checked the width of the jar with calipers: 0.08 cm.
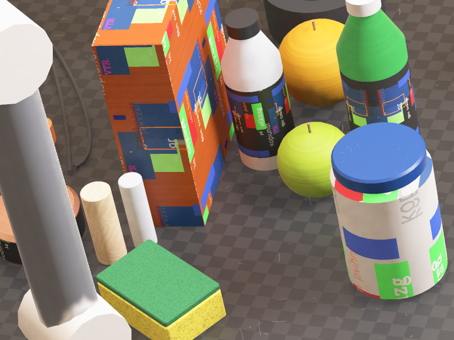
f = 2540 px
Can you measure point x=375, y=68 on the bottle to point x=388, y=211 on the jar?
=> 0.17 m
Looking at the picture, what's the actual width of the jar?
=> About 0.08 m, going by the photo. Is 0.08 cm a typo?
